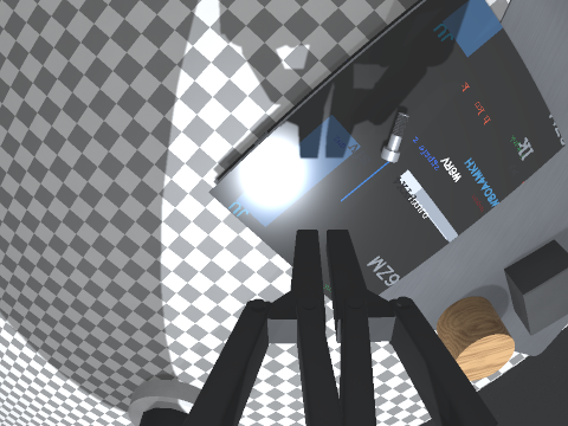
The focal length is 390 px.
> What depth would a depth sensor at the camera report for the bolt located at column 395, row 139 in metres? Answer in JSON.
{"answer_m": 0.188}
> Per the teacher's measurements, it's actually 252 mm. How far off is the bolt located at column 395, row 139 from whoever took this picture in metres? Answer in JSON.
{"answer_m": 0.252}
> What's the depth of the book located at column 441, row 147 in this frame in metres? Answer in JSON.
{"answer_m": 0.264}
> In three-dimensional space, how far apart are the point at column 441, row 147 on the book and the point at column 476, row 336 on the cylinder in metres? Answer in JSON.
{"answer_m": 0.178}
